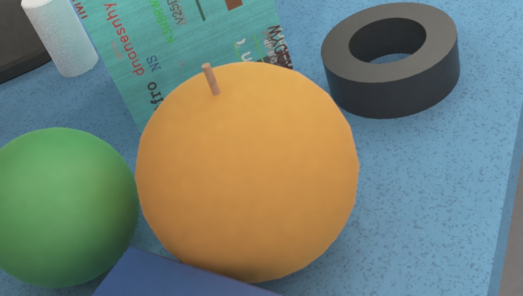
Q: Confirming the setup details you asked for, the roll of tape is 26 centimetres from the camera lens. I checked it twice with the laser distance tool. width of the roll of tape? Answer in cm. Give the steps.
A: Depth = 26.0 cm (as stated)
Opposite edges: (326, 76), (458, 45)
Apparent span = sqrt((458 - 326)^2 + (76 - 45)^2) = 136 px
Focal length ≈ 670 px
Physical span = depth * apparent span / focal length = 26.0 * 136 / 670 = 5.3 cm
